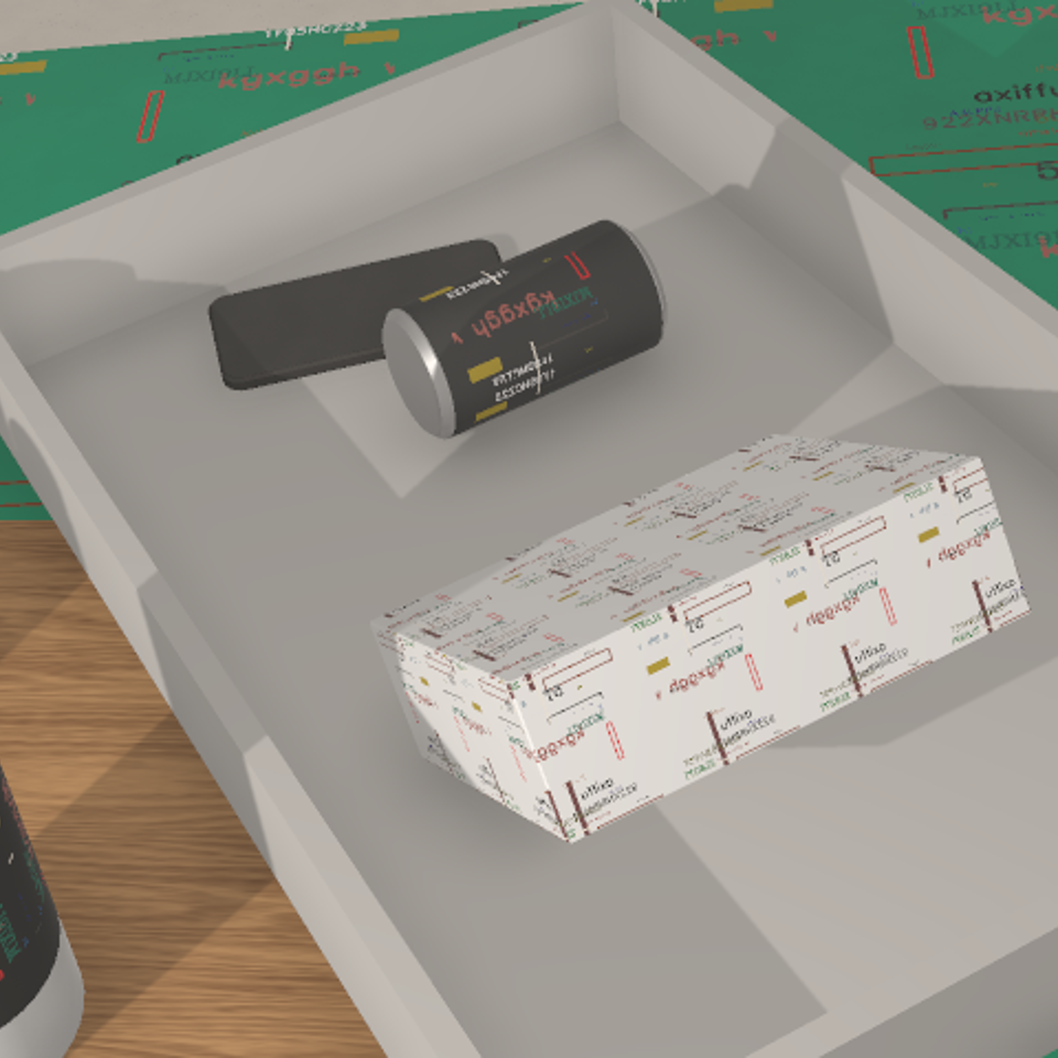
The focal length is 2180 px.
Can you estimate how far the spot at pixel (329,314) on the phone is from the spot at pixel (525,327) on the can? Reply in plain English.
approx 14.1 cm

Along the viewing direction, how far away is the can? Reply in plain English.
Roughly 100.1 cm from the viewpoint.

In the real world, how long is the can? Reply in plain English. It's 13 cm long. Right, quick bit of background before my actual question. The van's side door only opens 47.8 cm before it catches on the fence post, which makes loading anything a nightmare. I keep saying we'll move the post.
It's 13 cm long.

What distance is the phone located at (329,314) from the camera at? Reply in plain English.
It's 108.8 cm away.

